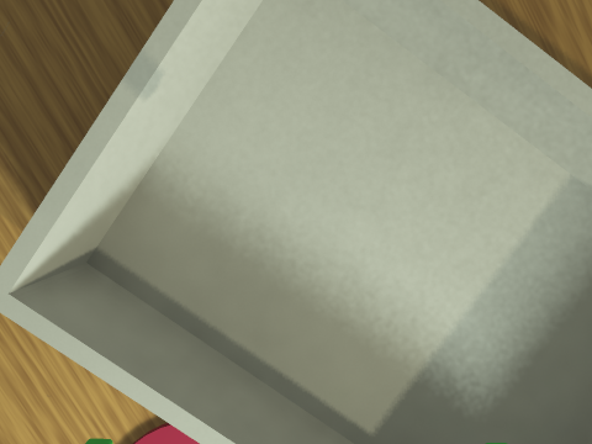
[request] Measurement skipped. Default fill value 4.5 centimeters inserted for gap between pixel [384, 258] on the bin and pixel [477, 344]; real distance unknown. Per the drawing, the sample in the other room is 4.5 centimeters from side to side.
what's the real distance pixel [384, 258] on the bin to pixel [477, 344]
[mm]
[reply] Roughly 62 mm.
